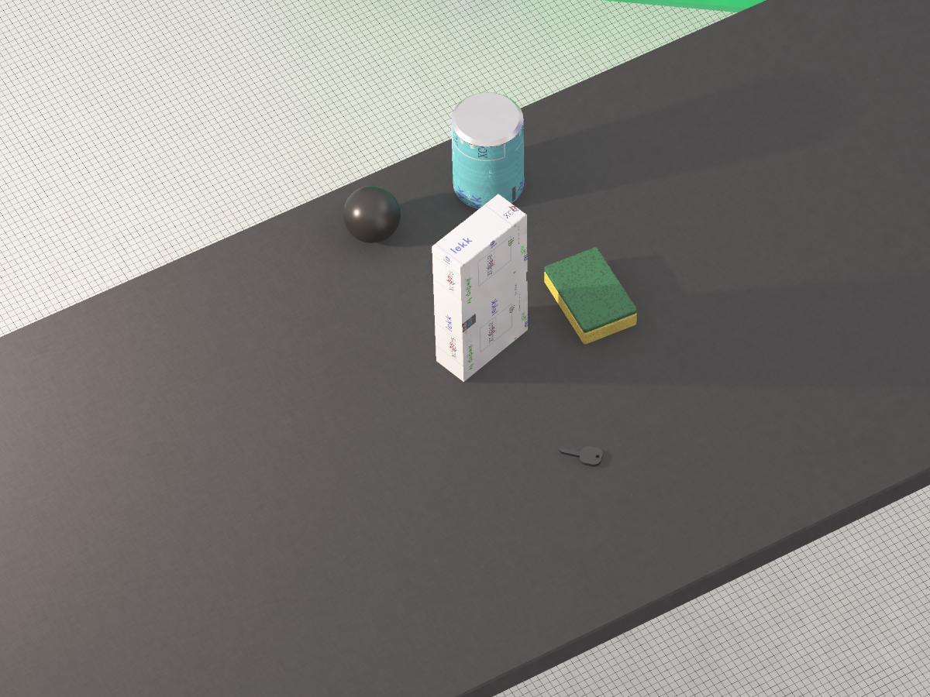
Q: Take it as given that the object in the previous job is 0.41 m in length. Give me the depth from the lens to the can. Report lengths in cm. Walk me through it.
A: Actual size ~ 11.6 cm
Edge pixels: (487, 92), (487, 202)
Size in the image = 202 - 92 = 110 px
Focal length ~ 4310 px
Depth = focal length * actual size / size in the image = 4310 * 11.6 / 110 = 454.5 cm
